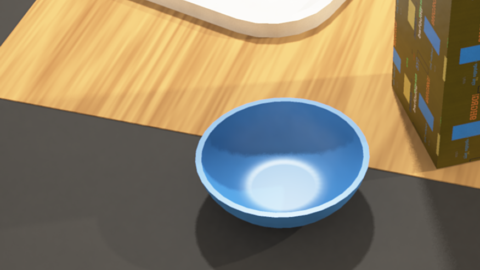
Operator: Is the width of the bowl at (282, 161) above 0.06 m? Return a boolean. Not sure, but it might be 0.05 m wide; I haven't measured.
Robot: True
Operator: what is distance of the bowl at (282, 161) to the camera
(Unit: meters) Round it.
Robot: Roughly 0.62 m
